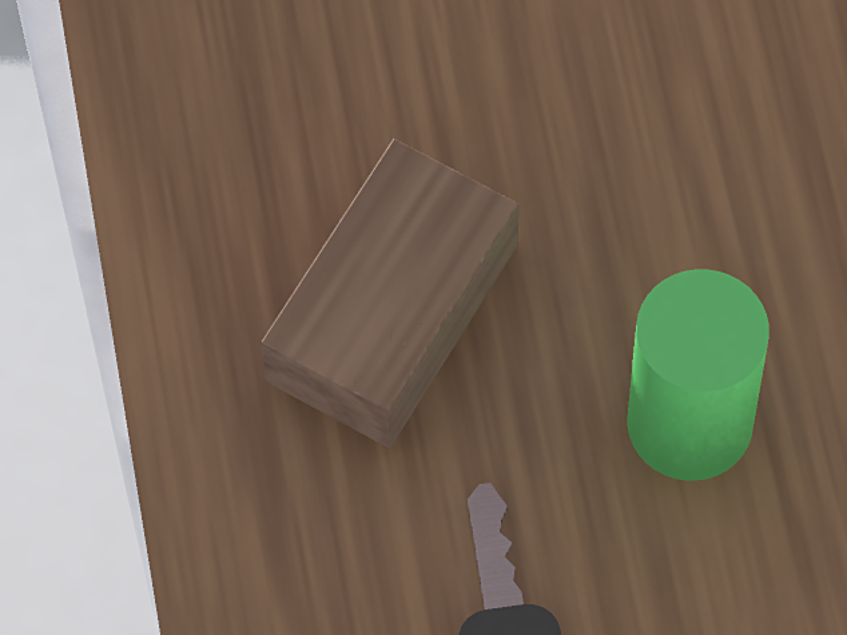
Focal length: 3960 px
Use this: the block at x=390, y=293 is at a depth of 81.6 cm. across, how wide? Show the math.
Distance ~ 81.6 cm, as given
Endpoints: (322, 248), (459, 335)
Span in the image = sqrt((459 - 322)**2 + (335 - 248)**2) = 162 px
Actual span = distance * span in the image / focal length = 81.6 * 162 / 3960 = 3.3 cm
